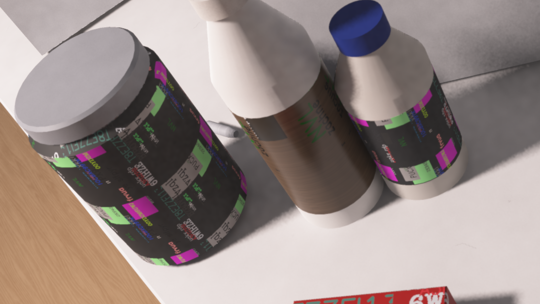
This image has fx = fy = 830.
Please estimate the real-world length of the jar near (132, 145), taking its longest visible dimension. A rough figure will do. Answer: The overall length of the jar near (132, 145) works out to 0.15 m.
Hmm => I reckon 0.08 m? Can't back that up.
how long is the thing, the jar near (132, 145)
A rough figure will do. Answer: The true length of the jar near (132, 145), not its pixel size, is 0.15 m.
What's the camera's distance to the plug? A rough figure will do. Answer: Measured from the camera, the plug is 0.59 m away.
